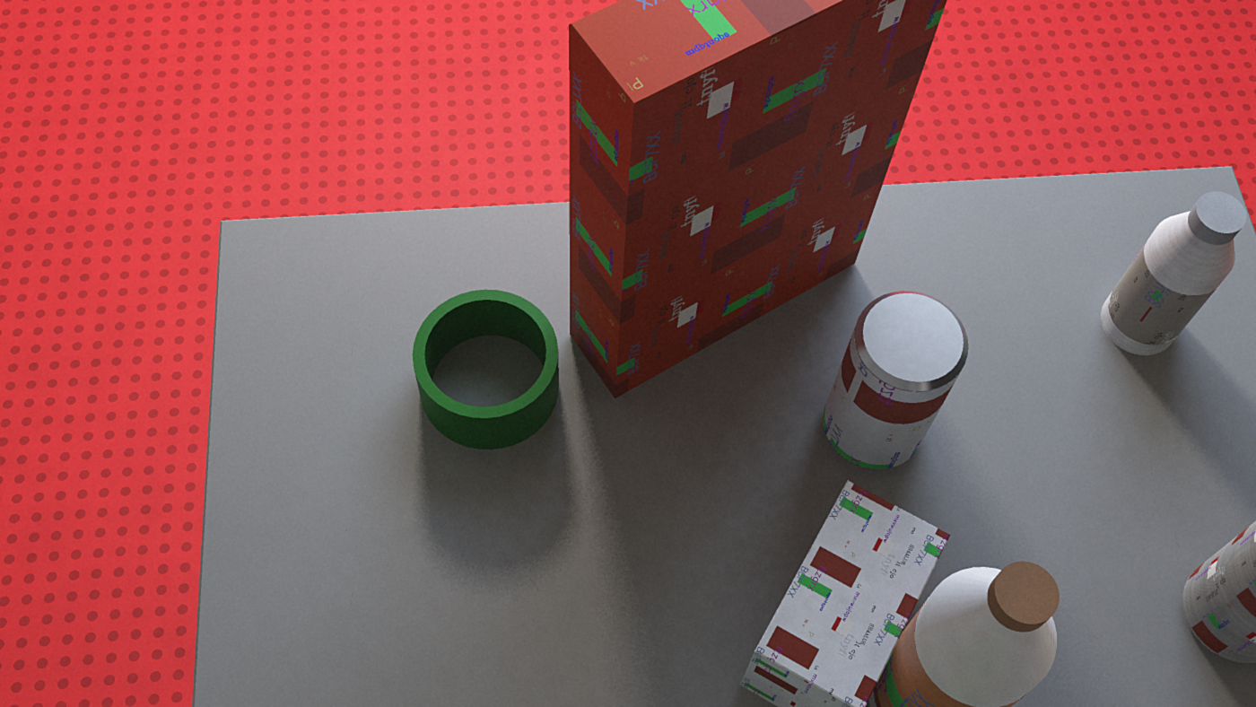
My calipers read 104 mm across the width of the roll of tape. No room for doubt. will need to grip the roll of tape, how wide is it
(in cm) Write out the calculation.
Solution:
True size ≈ 10.4 cm (as stated)
There's nothing to calculate: the width is 10.4 cm.
